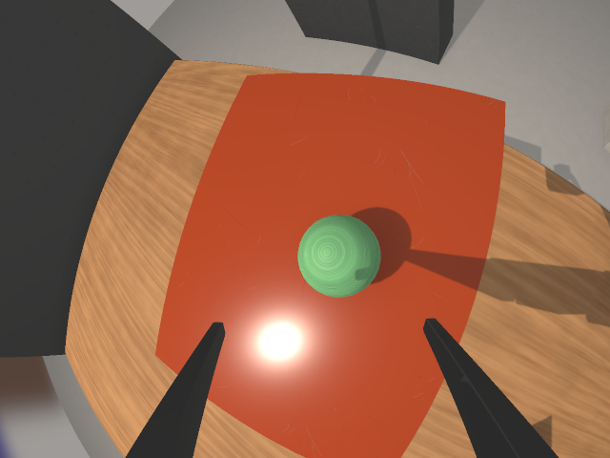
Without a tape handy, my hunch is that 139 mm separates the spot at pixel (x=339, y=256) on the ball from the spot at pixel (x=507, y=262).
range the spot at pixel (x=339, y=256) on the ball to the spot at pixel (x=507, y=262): 155 mm
